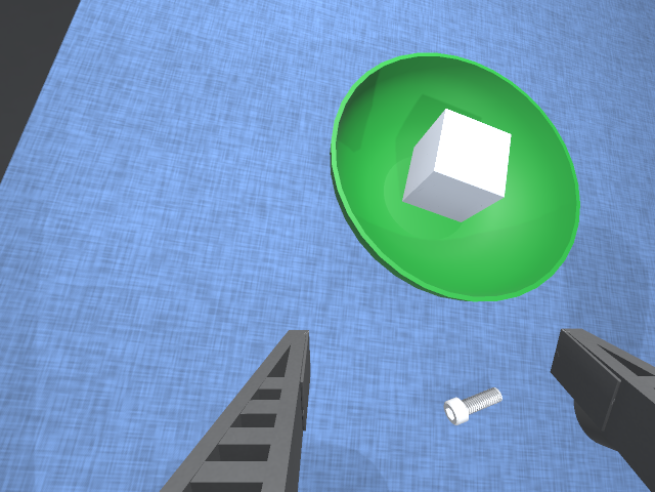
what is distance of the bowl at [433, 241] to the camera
0.267 m.

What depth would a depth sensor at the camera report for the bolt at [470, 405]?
0.231 m.

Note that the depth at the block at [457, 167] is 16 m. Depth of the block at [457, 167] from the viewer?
16 m can't be right. It looks like about 0.225 m.

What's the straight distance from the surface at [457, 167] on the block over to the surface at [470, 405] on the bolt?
0.159 m.

